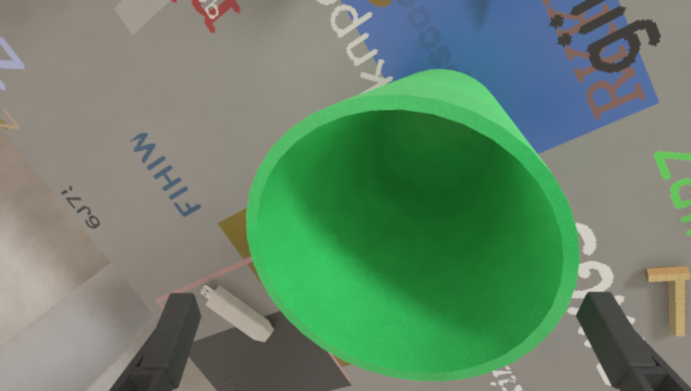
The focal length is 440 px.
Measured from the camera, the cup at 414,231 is 0.17 meters away.
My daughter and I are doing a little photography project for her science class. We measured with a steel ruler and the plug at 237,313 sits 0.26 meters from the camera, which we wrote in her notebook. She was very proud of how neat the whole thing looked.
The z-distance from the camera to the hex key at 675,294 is 0.18 meters.
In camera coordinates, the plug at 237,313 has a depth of 0.26 meters.
